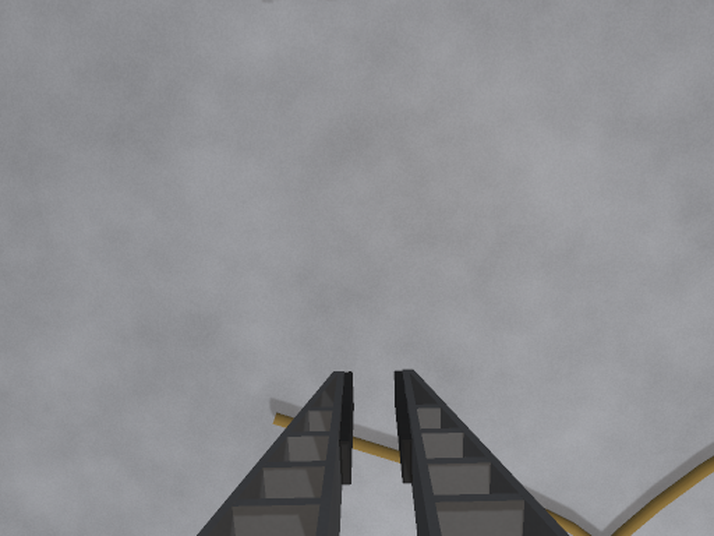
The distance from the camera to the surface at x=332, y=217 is 0.206 m.
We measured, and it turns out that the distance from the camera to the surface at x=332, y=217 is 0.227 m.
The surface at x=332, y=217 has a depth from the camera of 0.227 m.
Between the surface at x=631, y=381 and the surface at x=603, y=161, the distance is 0.098 m.
